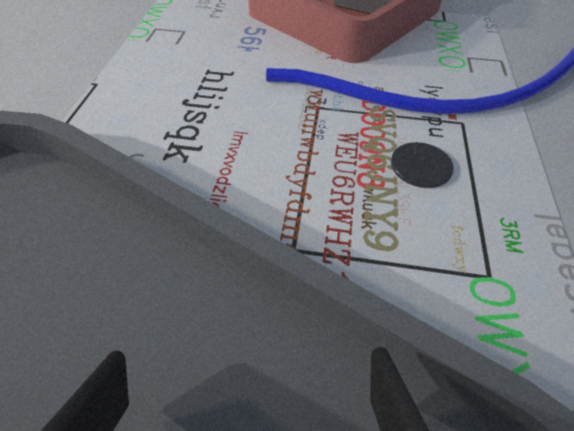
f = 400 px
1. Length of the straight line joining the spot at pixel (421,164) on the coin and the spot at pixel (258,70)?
102 mm
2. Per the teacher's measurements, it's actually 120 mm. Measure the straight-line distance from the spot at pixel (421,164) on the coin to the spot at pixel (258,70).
120 mm
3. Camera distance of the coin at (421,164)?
197 mm
